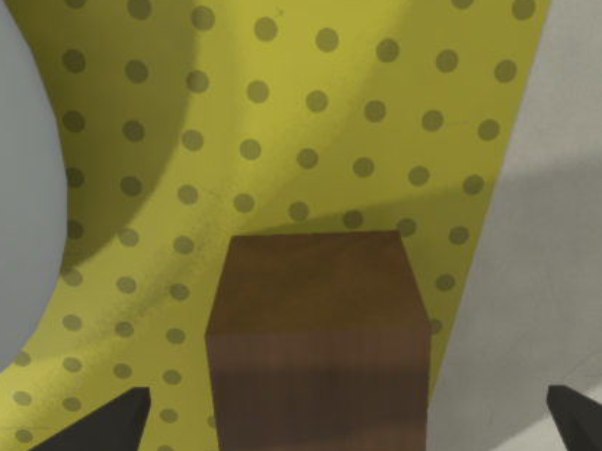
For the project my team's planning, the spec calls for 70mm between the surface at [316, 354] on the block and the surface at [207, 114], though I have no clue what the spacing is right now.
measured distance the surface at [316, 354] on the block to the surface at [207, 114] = 71mm
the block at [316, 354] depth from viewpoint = 131mm
